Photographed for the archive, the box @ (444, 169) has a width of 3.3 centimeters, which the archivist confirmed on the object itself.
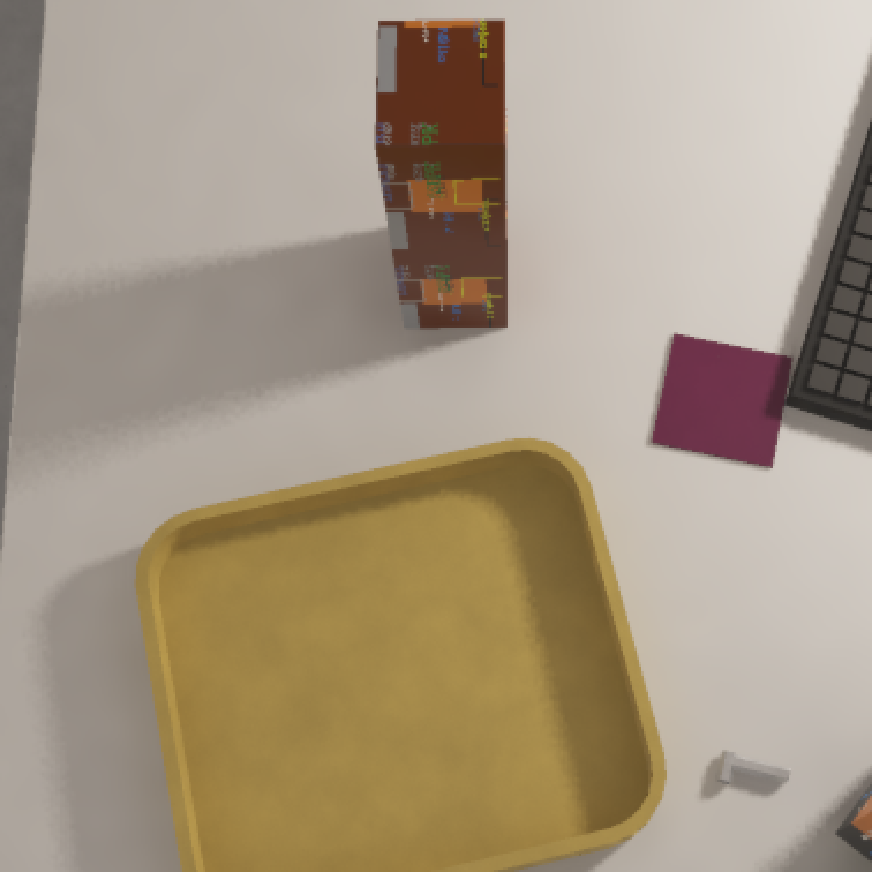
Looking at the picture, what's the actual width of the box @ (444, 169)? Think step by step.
True size ≈ 3.3 cm (from the question)
Answer: 3.3 cm
